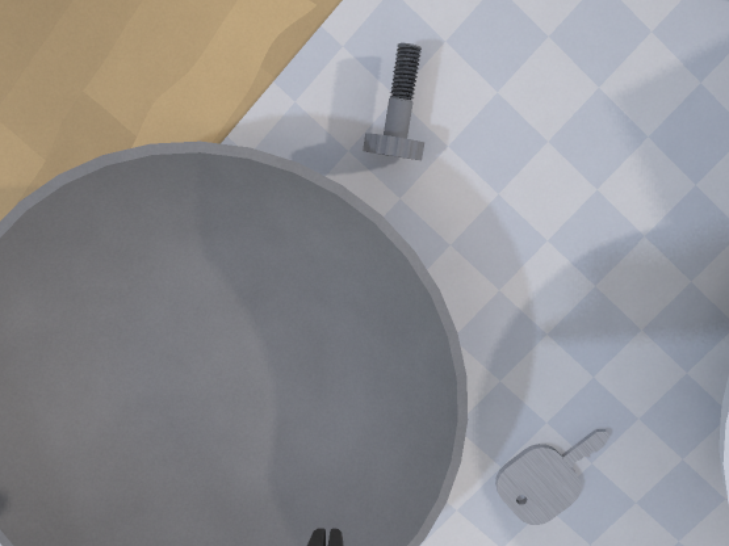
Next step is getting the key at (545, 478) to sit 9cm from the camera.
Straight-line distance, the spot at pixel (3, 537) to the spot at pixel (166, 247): 10cm.
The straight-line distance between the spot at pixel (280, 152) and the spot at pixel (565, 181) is 10cm.
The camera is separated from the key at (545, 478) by 22cm.
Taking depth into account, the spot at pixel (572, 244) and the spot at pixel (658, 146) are 4cm apart.
